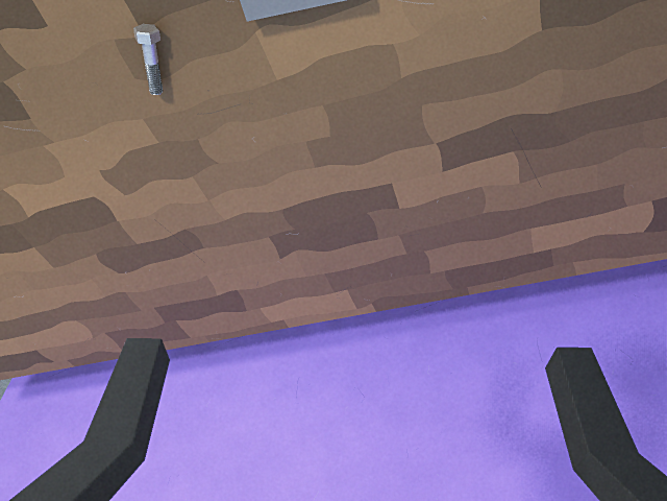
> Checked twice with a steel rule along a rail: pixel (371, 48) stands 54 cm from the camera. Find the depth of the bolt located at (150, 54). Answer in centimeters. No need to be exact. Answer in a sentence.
The camera sees the bolt located at (150, 54) at a depth of 54 cm.
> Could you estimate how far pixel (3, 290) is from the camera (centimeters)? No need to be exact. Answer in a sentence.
Seen from the camera, pixel (3, 290) lies at a depth of 83 cm.
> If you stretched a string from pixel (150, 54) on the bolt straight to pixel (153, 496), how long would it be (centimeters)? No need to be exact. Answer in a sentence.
In the real scene, pixel (150, 54) on the bolt and pixel (153, 496) are separated by 72 cm, point to point.
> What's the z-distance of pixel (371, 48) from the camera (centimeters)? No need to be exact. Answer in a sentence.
Along the camera's viewing axis, pixel (371, 48) is 54 cm out.
